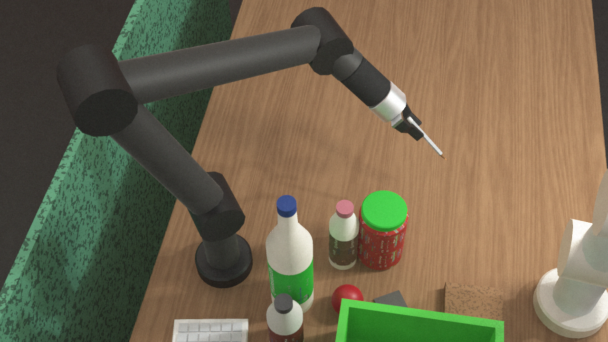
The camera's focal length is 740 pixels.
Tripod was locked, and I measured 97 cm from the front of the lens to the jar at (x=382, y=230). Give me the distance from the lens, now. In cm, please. 97 cm
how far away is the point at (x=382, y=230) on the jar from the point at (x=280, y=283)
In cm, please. 15 cm
